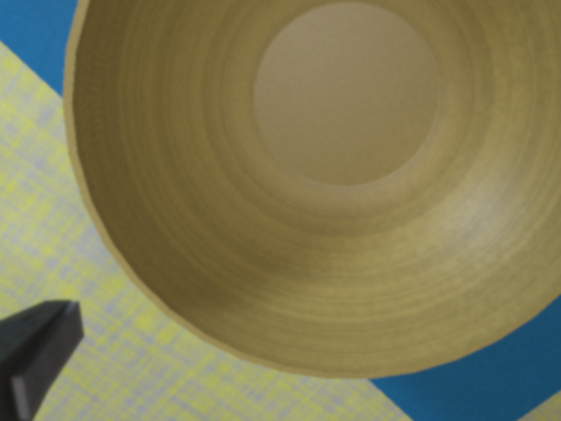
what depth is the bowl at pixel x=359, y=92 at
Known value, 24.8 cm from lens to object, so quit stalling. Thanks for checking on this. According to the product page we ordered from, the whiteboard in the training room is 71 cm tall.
24.8 cm
